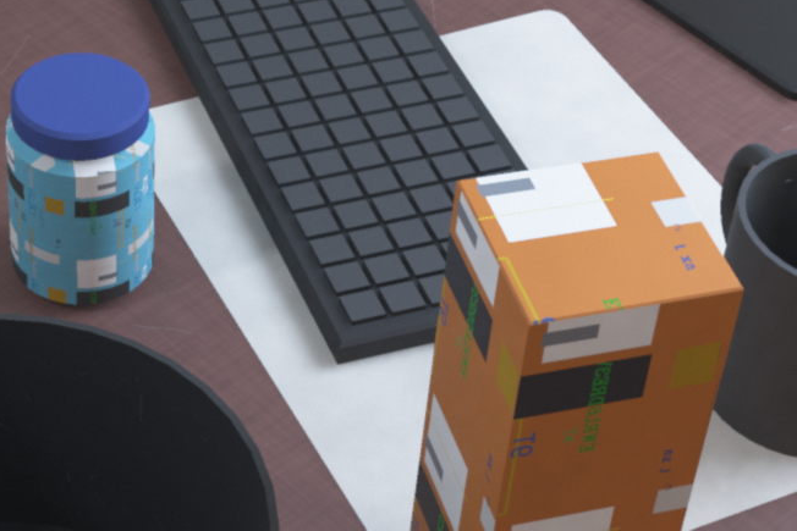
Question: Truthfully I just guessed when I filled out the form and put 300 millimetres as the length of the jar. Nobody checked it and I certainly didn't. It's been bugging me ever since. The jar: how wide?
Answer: Roughly 62 millimetres.

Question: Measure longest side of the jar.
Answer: Roughly 112 millimetres.

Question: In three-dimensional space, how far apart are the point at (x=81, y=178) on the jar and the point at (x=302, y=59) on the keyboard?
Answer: Roughly 205 millimetres.

